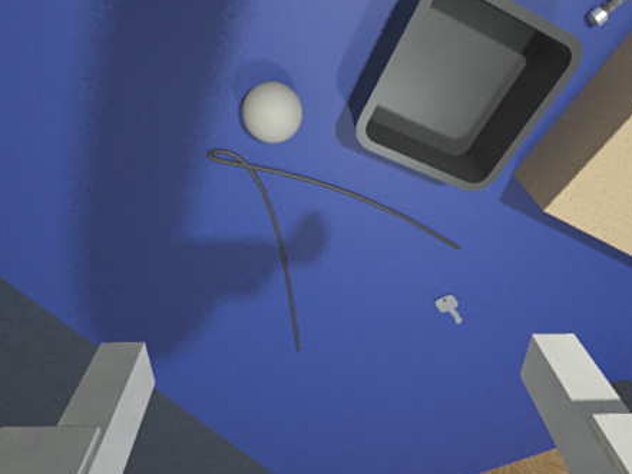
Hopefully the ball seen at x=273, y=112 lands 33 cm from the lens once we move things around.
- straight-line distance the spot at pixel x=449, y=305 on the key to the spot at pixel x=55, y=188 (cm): 40.4
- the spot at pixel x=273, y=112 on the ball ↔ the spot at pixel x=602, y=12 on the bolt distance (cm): 24.6
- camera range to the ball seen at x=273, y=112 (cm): 32.6
